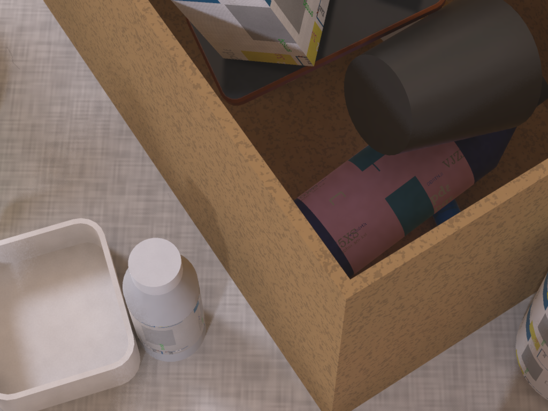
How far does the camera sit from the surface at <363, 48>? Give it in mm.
Estimated at 871mm.
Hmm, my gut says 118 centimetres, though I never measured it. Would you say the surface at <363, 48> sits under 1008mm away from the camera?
Yes
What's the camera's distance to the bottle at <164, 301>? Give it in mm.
Roughly 694mm.
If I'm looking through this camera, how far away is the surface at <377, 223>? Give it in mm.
The surface at <377, 223> sits about 745mm away.
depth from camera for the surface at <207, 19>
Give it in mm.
It's roughly 655mm from the lens.
